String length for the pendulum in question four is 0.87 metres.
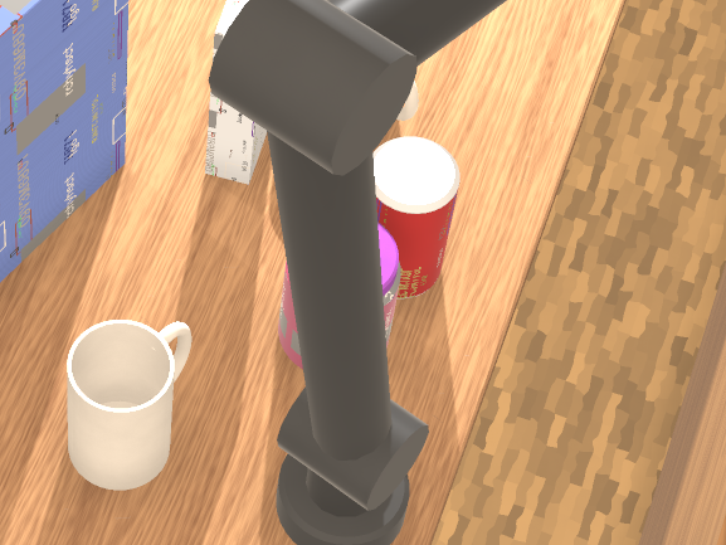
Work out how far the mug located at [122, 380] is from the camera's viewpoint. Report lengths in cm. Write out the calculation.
Real size ≈ 7.0 cm
Endpoints: (69, 402), (172, 407)
Size in the image = √((172 − 69)² + (407 − 402)²) = 103 px
Focal length ≈ 2590 px
Depth = focal length × real size ÷ size in the image = 2590 × 7.0 ÷ 103 = 176.0 cm
